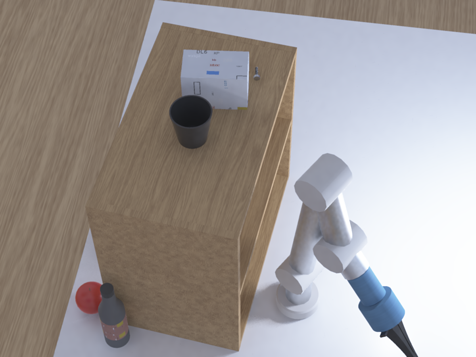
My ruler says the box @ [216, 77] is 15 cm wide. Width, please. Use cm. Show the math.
Physical size = 15.0 cm (from the question)
So the width is 15.0 cm.
